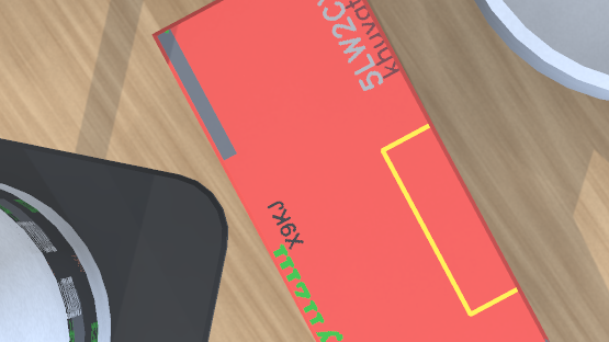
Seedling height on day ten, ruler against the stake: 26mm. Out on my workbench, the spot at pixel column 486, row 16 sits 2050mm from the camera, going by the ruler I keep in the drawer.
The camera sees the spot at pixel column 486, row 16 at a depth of 2050mm.
